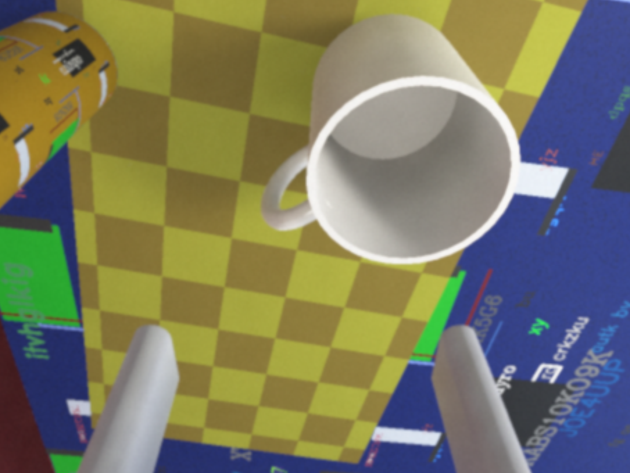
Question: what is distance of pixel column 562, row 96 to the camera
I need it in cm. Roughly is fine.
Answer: ~28 centimetres

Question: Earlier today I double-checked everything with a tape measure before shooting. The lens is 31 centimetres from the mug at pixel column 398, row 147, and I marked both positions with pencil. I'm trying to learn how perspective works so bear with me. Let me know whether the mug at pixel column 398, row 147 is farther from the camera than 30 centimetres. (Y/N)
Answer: Y

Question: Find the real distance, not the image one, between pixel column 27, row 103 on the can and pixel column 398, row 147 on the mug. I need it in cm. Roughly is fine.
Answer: ~20 centimetres

